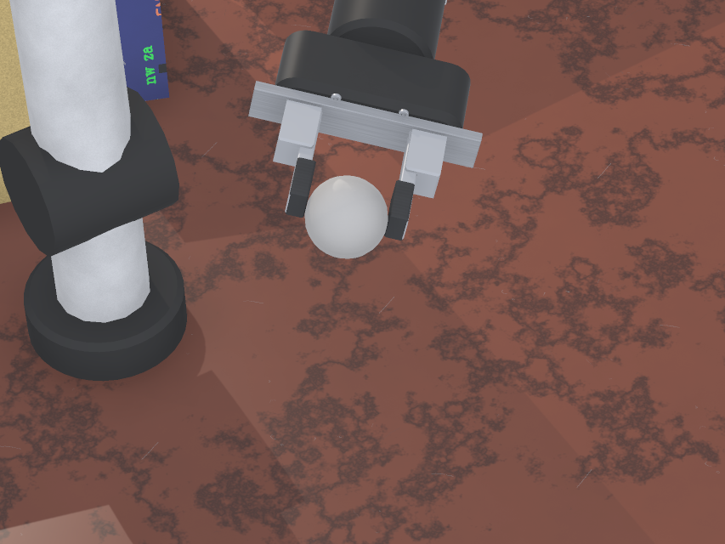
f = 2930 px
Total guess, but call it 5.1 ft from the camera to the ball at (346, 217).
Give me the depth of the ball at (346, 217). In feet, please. Roughly 4.5 ft
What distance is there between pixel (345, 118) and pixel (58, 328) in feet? Roughly 1.4 ft
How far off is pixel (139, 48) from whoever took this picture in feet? Roughly 6.5 ft
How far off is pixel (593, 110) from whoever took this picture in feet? Roughly 6.5 ft
